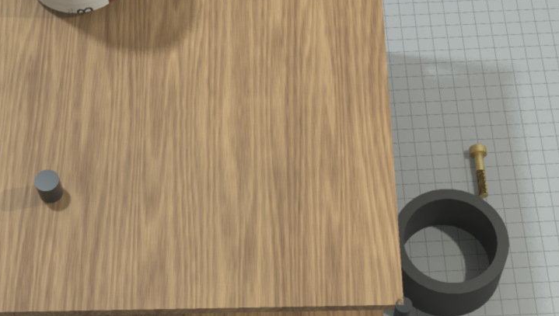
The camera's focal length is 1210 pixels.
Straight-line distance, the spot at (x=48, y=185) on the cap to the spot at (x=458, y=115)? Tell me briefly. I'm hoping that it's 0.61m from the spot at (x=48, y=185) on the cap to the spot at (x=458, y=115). approx 0.493m
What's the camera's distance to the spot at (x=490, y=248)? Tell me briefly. The depth is 1.012m.
